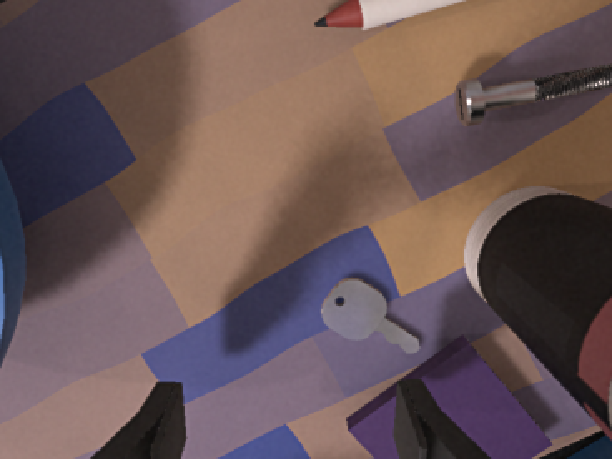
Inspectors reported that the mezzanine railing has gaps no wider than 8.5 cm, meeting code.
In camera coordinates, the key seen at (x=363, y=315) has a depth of 19.3 cm.
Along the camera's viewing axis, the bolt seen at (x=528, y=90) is 16.4 cm out.
